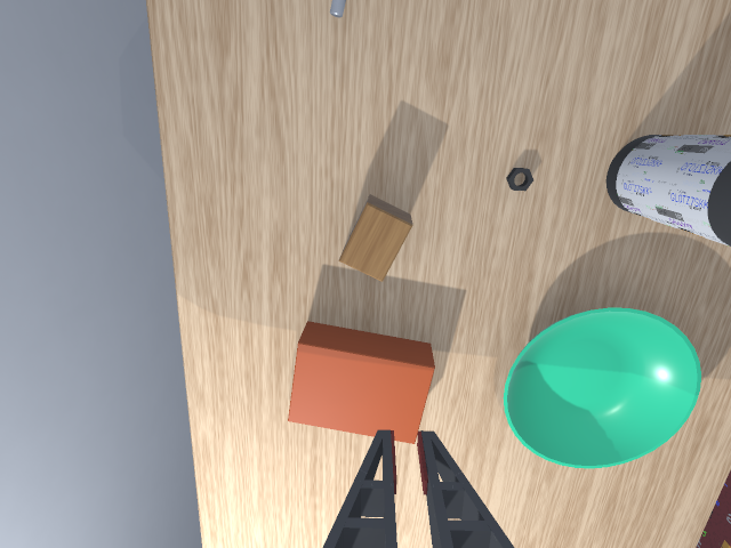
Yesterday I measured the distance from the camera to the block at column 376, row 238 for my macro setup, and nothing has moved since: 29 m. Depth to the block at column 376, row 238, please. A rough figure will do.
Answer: I think there's been a mix-up: it looks like 0.29 m, not 29 m.
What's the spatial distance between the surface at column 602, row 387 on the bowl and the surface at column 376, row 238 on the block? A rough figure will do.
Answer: 0.25 m.
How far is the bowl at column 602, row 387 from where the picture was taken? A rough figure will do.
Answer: 0.36 m.
